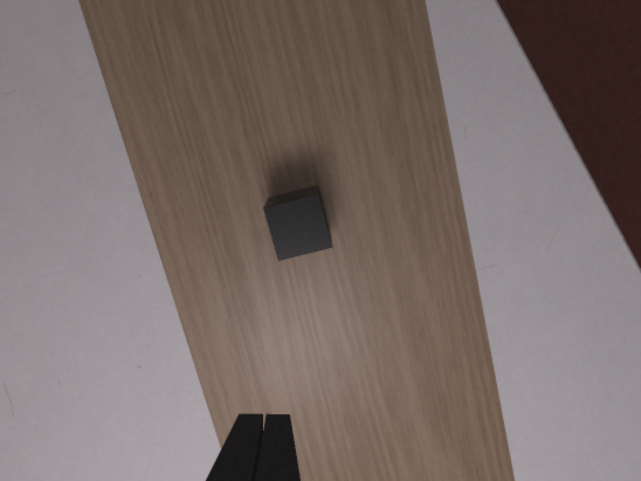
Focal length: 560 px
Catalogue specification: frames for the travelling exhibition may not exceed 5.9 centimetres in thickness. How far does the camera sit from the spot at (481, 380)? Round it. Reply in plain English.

43 centimetres or so.

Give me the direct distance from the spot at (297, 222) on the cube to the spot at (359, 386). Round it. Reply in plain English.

~15 centimetres

